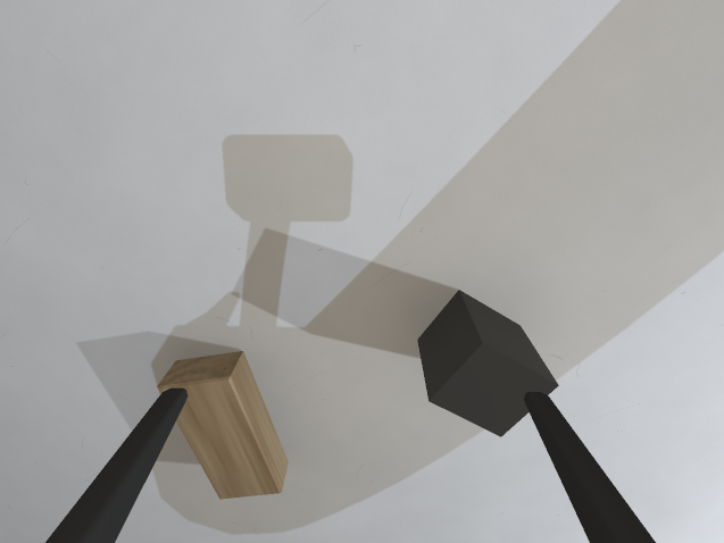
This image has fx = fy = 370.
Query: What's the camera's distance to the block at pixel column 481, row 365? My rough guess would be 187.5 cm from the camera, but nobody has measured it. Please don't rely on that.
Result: about 14.6 cm
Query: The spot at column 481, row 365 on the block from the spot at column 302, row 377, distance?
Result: about 10.4 cm
